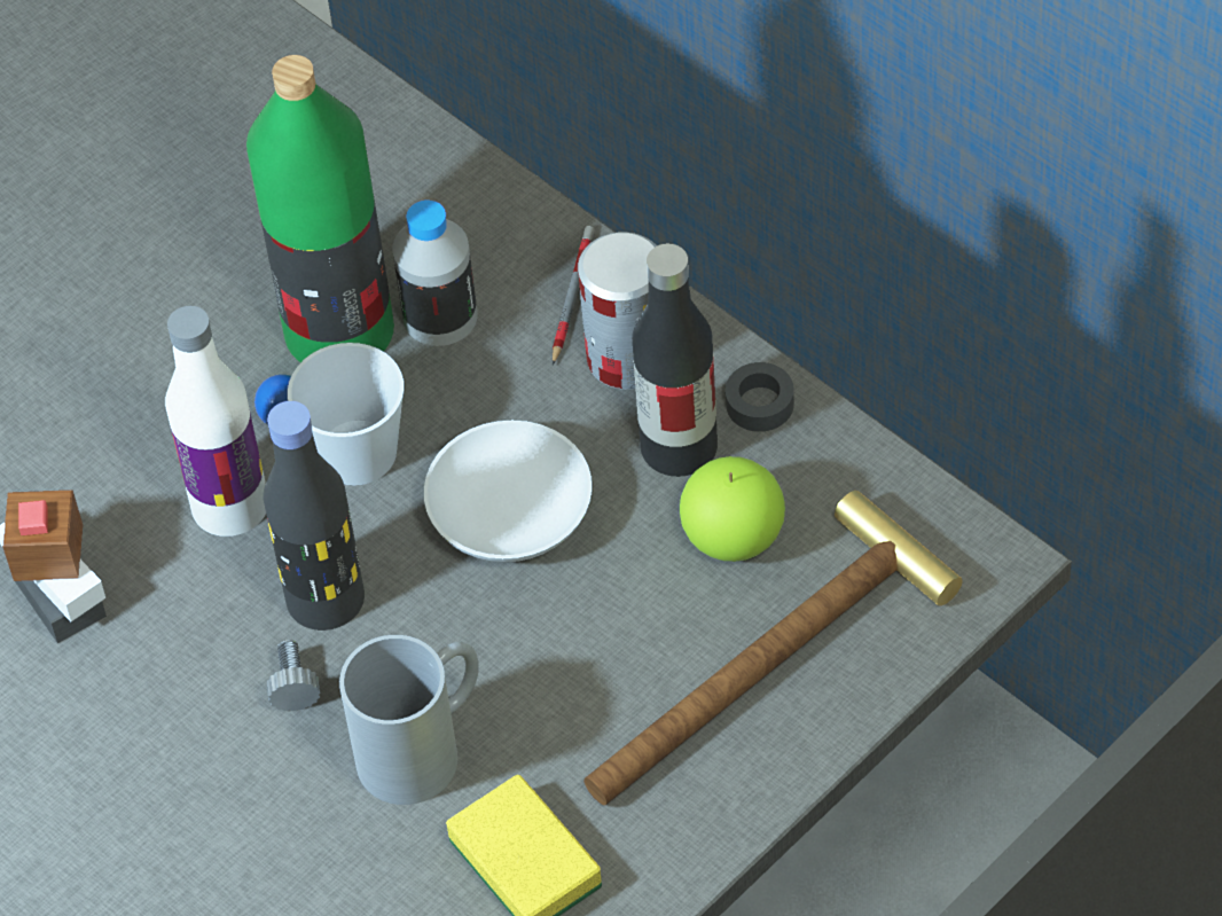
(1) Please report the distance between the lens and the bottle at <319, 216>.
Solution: about 290 centimeters
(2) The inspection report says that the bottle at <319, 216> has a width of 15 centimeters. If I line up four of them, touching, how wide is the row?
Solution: 60 centimeters
